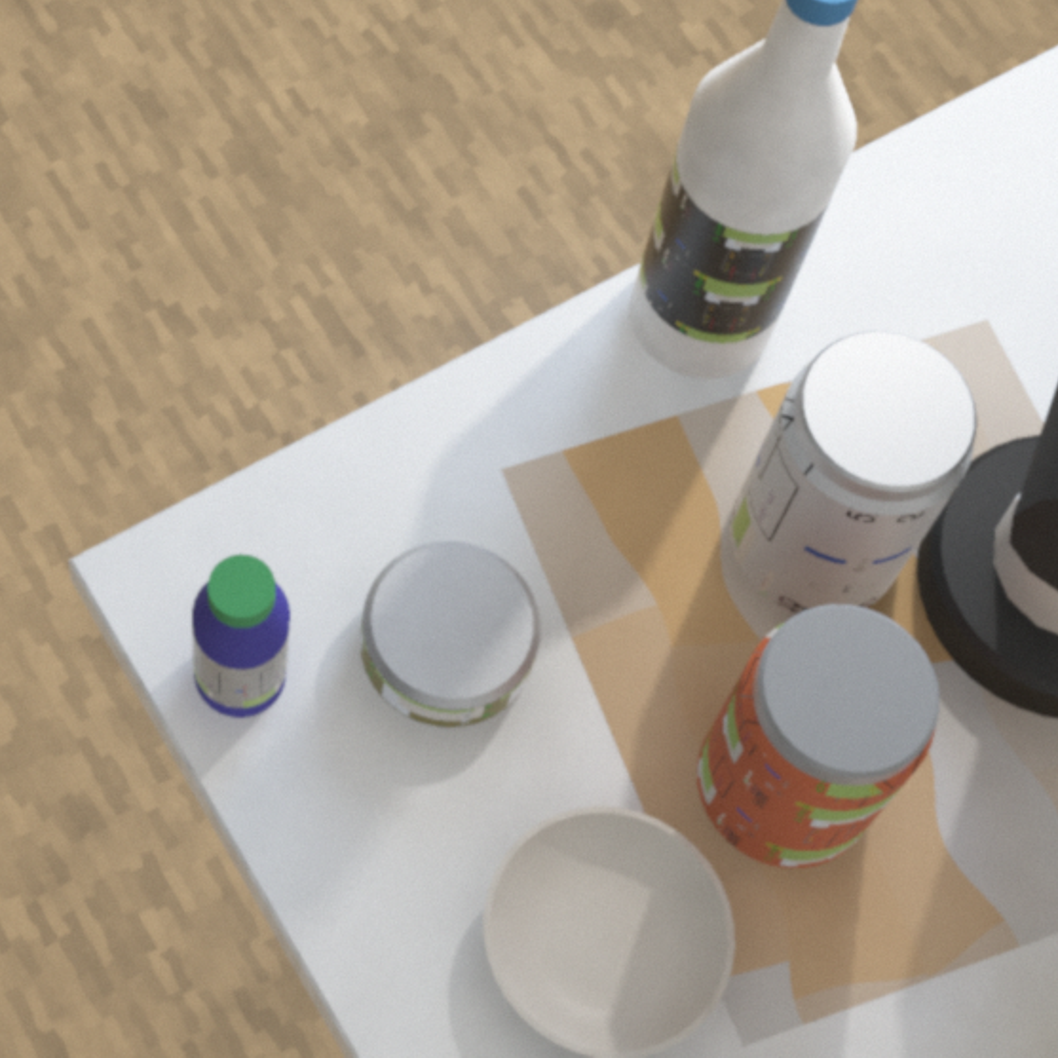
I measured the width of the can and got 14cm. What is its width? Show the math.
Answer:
True size = 14.0 cm (as stated)
There's nothing to calculate: the width is 14.0 cm.
